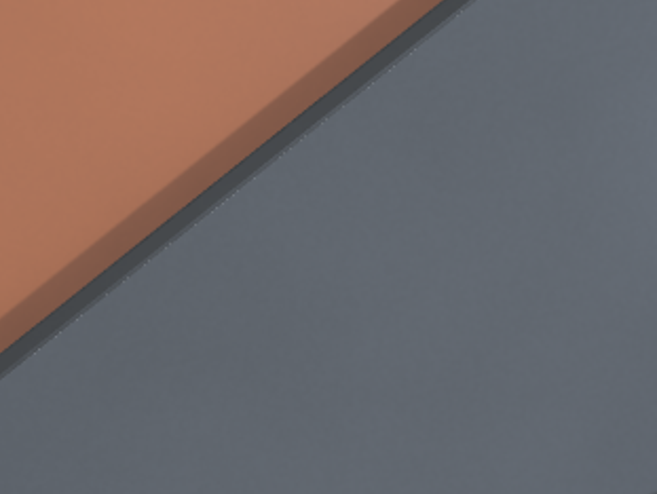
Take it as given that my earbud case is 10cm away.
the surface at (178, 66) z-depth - 13.5cm
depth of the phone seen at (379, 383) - 13.4cm
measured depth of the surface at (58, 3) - 13.3cm
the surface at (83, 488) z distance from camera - 13.4cm
